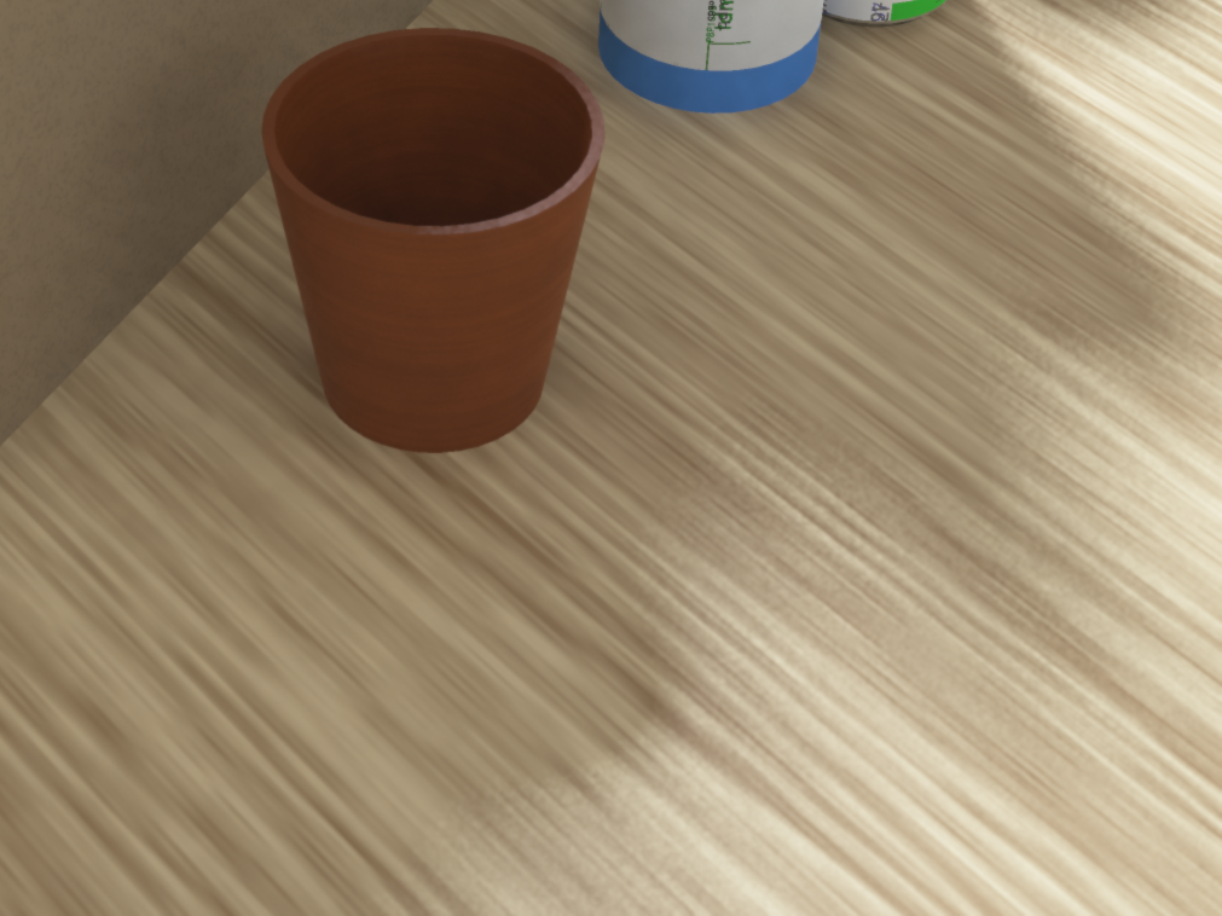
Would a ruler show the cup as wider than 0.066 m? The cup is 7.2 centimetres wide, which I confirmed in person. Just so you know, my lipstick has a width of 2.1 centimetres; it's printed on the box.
Yep.
